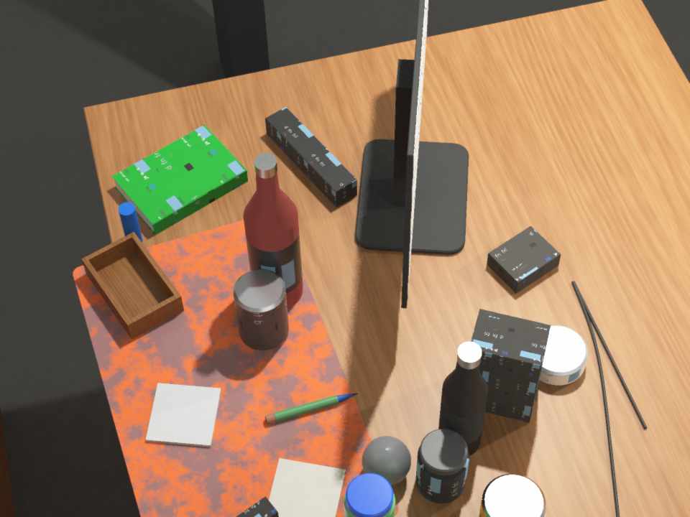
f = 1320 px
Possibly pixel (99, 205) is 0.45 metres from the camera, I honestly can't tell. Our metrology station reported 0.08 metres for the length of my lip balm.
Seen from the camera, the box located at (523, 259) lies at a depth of 1.97 metres.
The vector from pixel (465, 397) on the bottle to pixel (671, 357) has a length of 0.38 metres.
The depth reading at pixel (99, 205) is 3.18 metres.
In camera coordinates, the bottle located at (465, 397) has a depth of 1.69 metres.
